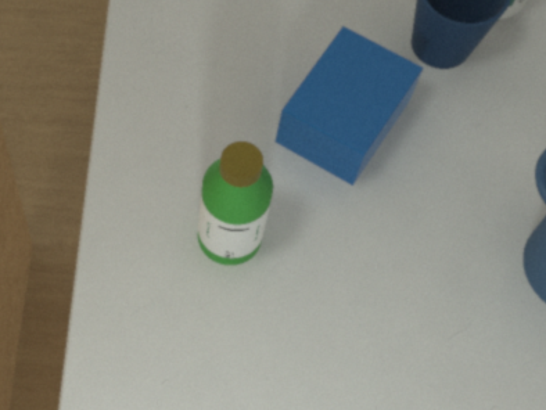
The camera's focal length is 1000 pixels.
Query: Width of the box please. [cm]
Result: ~7.9 centimeters
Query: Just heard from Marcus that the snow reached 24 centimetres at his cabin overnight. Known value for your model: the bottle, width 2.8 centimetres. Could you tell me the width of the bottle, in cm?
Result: 2.8 centimeters
